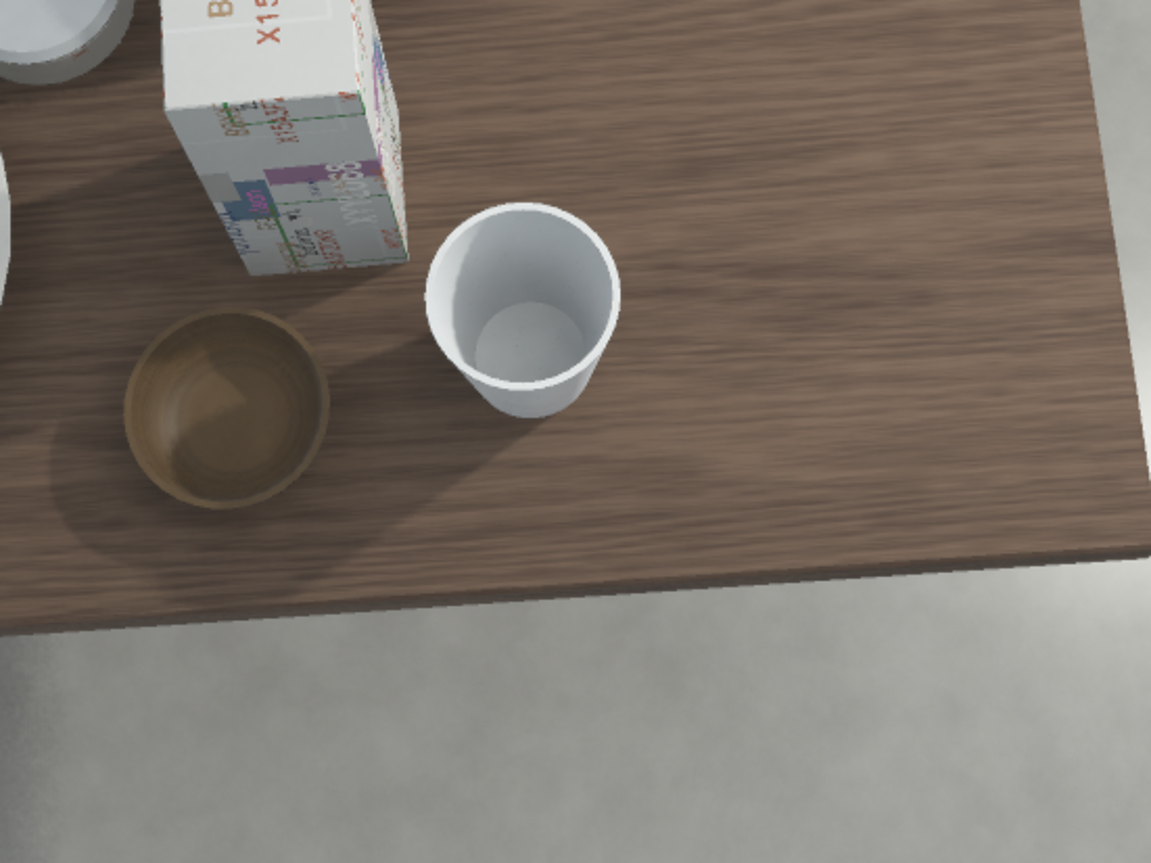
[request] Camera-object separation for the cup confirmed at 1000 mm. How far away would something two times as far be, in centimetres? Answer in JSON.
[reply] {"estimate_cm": 200}
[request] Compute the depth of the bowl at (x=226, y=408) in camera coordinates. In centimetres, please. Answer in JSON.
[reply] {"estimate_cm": 99.1}
